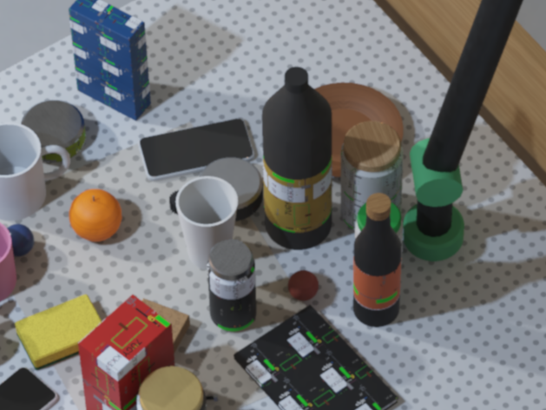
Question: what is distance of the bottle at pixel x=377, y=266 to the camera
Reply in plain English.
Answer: 3.9 m from the camera.

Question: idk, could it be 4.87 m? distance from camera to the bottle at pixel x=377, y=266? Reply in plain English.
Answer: Maybe 3.9 m.

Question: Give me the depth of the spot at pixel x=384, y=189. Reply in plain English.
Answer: About 4.01 m.

